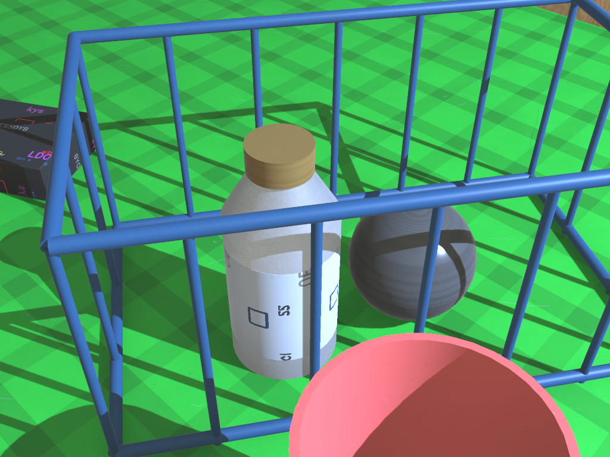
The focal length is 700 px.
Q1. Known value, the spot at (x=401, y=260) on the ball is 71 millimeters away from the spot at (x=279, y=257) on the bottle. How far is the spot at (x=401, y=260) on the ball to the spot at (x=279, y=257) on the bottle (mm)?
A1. 71

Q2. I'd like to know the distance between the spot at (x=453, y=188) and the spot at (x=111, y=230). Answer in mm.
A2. 121

